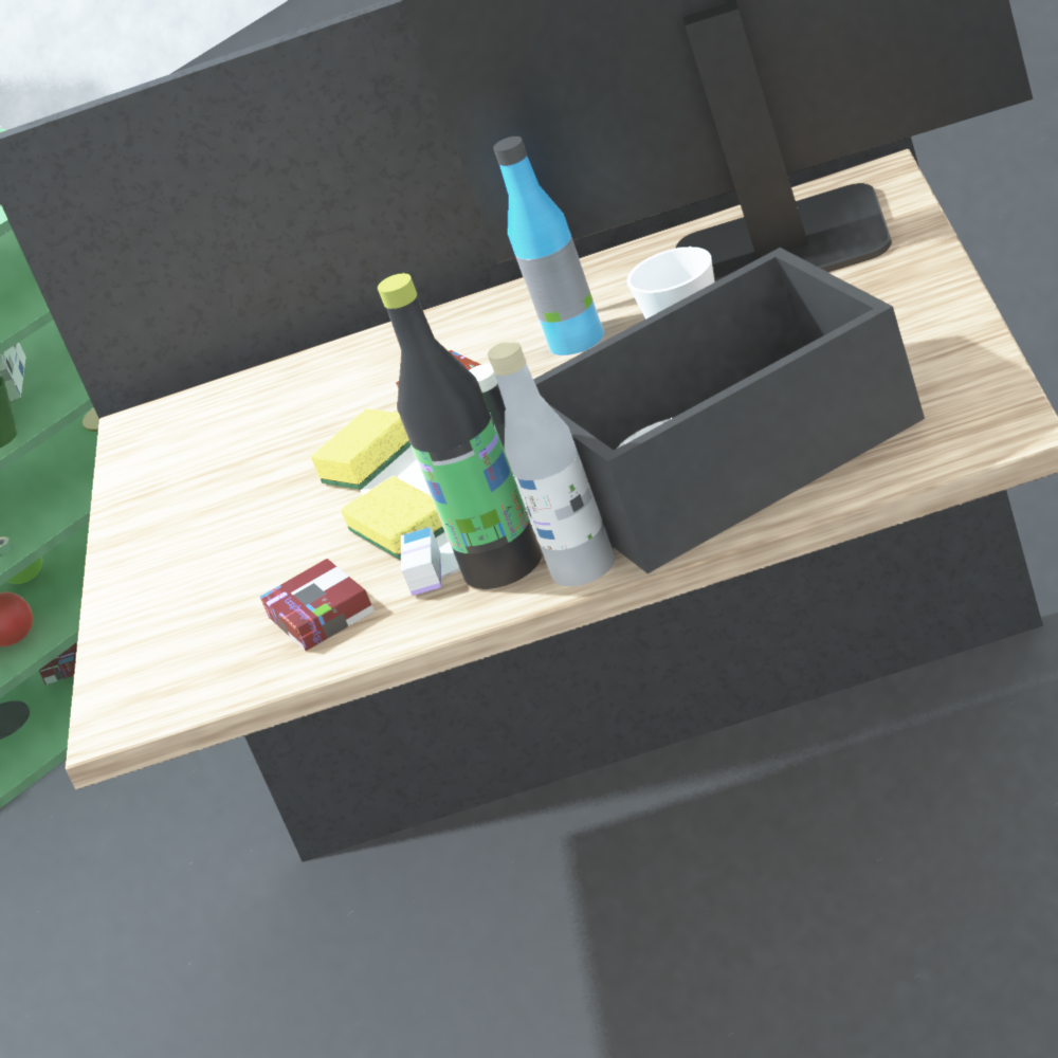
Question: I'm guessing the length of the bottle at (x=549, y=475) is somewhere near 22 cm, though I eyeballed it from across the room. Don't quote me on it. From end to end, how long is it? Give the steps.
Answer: Depth ≈ 244.2 cm
Edge pixels: (501, 342), (589, 582)
Apparent size = √((589 − 501)² + (582 − 342)²) = 256 px
Focal length ≈ 2790 px
True size = depth × apparent size / focal length = 244.2 × 256 / 2790 = 22.4 cm
